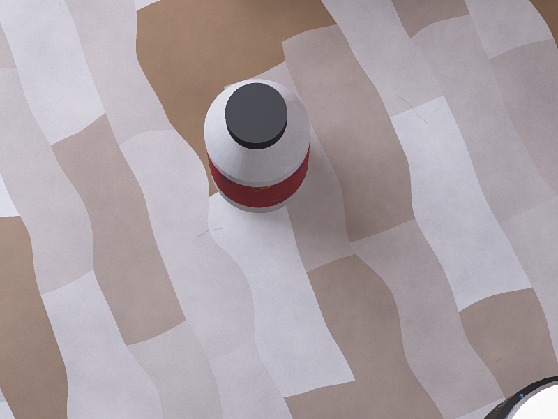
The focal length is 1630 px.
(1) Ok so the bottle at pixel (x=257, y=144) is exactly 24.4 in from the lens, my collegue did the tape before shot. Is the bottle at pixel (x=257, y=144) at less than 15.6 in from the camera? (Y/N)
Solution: N
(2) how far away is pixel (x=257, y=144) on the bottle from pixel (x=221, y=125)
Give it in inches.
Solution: 0.9 in
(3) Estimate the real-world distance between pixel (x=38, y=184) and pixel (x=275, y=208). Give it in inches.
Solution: 4.1 in
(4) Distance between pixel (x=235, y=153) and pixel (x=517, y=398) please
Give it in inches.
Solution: 5.6 in
